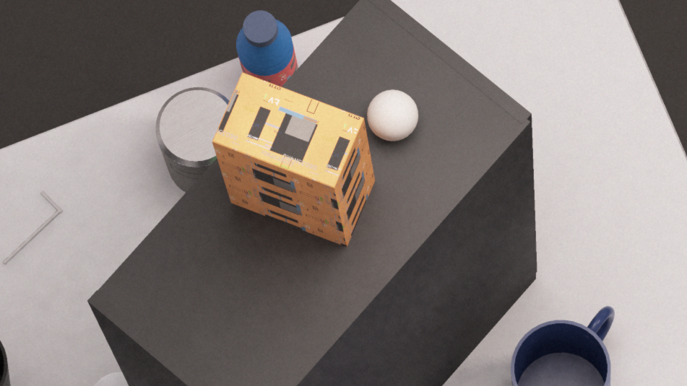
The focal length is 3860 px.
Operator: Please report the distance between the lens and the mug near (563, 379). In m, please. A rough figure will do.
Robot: 3.4 metres
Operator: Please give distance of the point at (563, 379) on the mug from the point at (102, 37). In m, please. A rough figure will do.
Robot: 1.1 metres
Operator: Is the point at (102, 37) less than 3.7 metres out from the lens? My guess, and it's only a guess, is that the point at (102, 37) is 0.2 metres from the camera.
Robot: No
